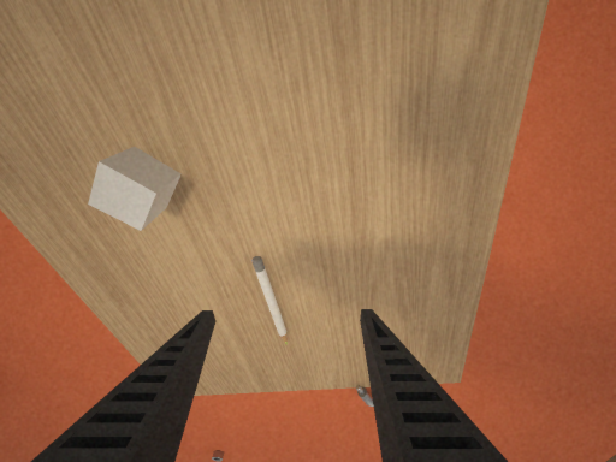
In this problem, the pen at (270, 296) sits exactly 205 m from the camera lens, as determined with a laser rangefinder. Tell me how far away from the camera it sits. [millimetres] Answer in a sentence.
That 205 m doesn't fit this picture. I'd estimate 205 millimetres.

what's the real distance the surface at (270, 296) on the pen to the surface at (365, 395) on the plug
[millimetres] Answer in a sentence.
They're about 167 millimetres apart.

